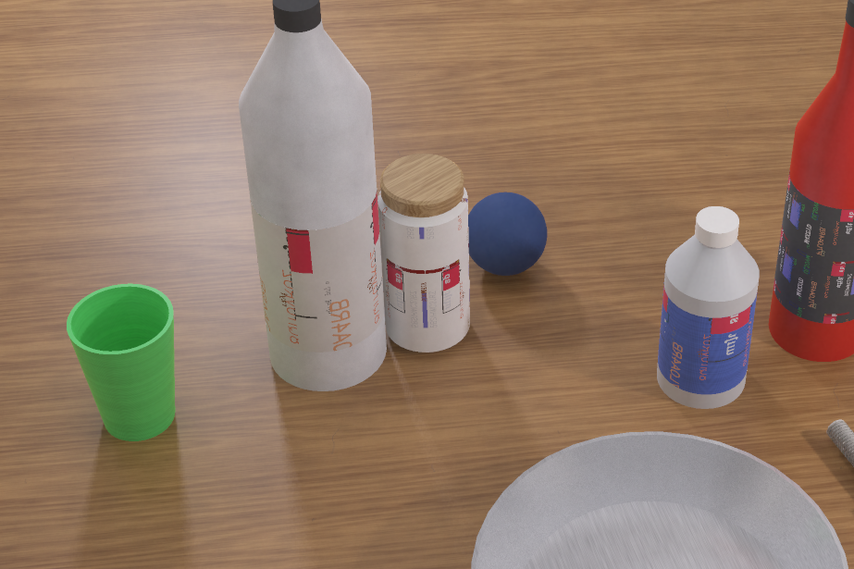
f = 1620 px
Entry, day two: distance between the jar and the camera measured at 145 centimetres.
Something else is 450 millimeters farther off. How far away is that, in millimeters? 1900 millimeters
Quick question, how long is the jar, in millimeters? About 192 millimeters
